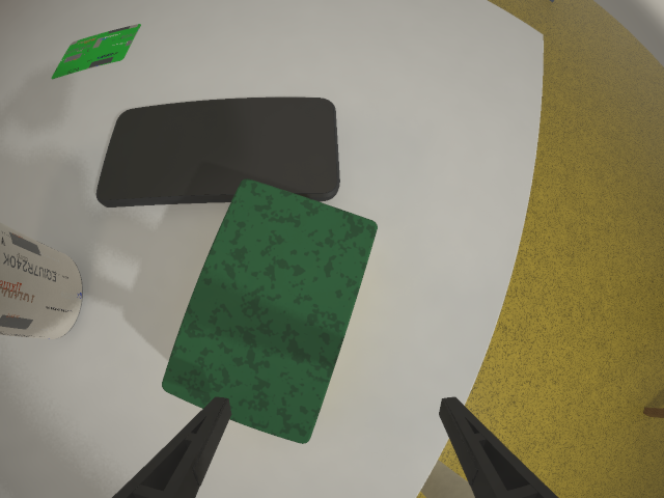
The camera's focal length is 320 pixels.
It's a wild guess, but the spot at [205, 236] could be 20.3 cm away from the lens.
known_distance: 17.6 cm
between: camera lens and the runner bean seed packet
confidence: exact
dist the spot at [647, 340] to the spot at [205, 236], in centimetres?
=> 172.3 cm
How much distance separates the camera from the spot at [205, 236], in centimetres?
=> 16.5 cm
